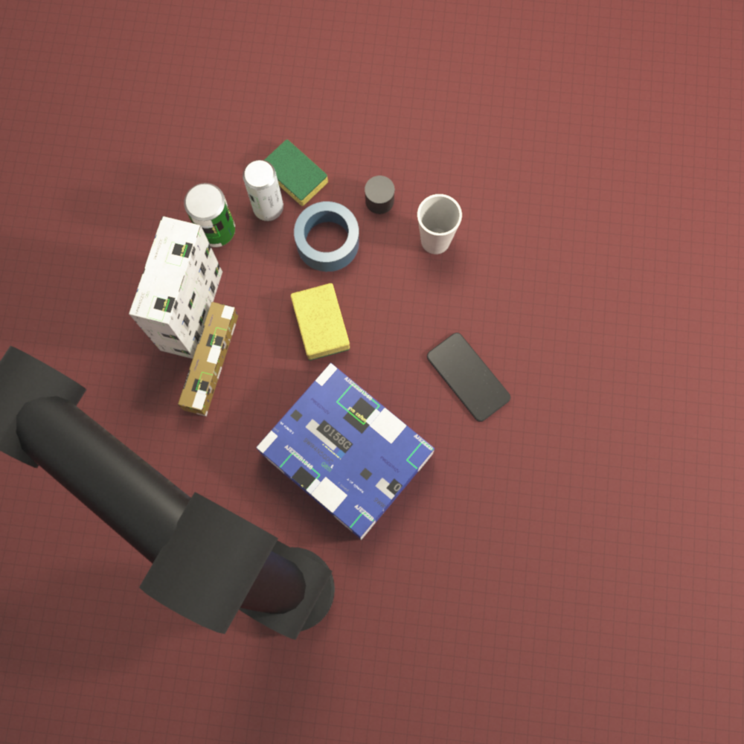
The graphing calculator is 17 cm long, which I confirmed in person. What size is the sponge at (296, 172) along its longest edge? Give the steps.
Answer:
Distance from the camera ~ 161.6 cm
Opposite edges: (273, 151), (316, 193)
Apparent span = sqrt((316 - 273)**2 + (193 - 151)**2) = 60 px
Focal length ~ 930 px
Physical span = distance from the camera * apparent span / focal length = 161.6 * 60 / 930 = 10.4 cm
